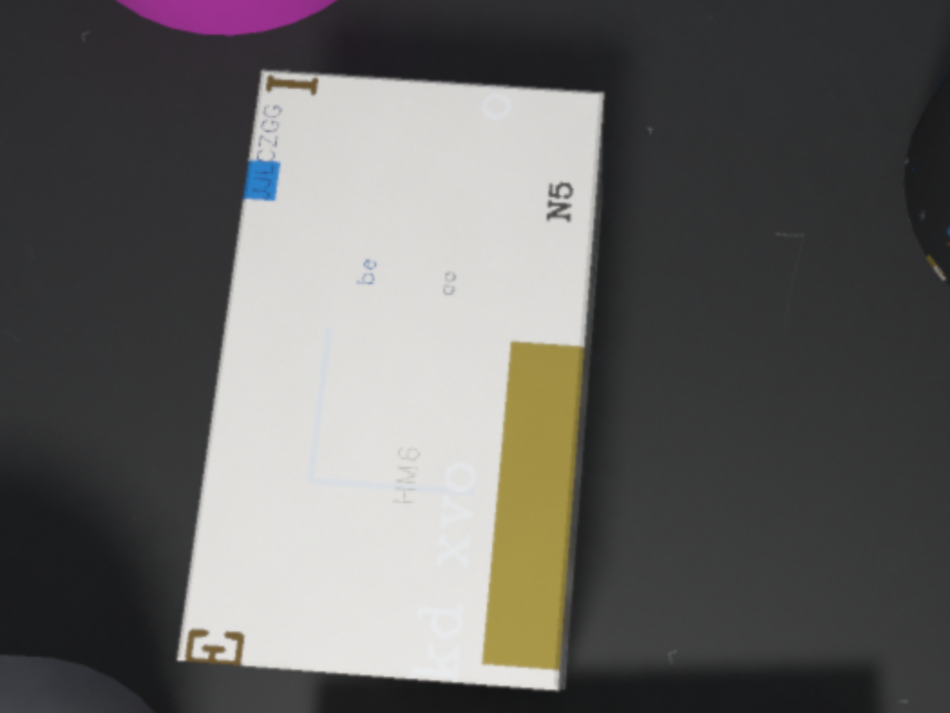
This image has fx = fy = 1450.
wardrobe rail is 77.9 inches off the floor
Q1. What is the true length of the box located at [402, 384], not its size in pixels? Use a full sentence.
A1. The span of the box located at [402, 384] along its longest direction is 4.4 inches.

